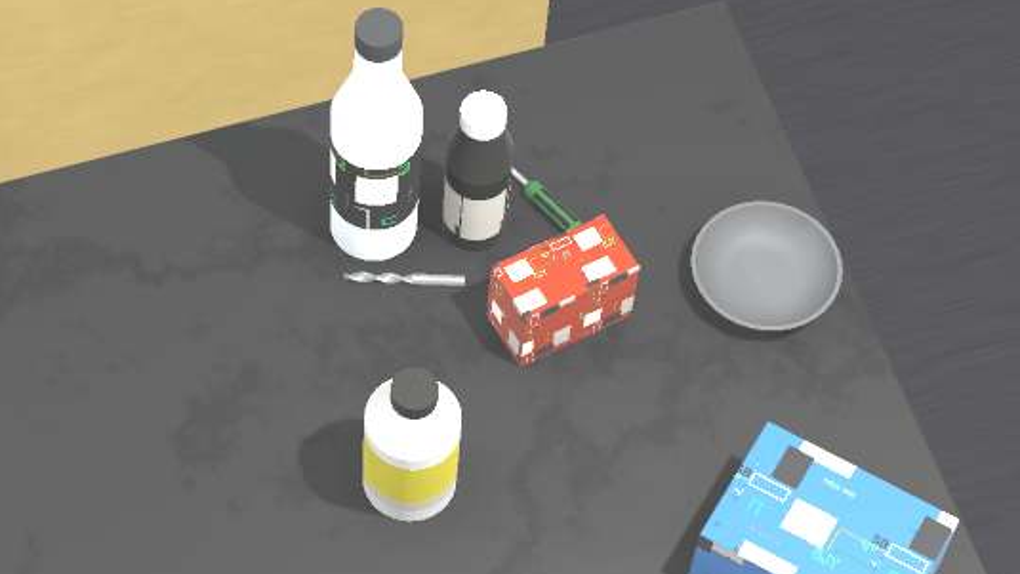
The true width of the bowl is 0.1 m.
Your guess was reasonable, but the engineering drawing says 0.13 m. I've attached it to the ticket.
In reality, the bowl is 0.13 m wide.
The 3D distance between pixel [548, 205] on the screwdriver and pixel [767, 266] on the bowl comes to 0.2 m.
